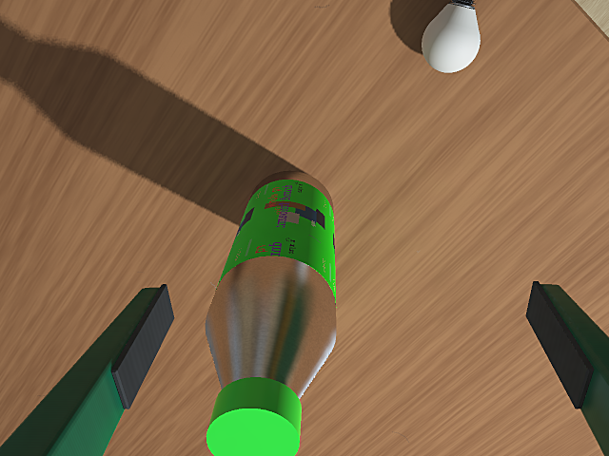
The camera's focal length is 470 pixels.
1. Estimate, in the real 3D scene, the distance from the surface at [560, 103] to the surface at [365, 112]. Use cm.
~11.5 cm.
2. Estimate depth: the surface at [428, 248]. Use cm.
~31.6 cm.
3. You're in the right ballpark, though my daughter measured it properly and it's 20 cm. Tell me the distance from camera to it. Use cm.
20 cm.
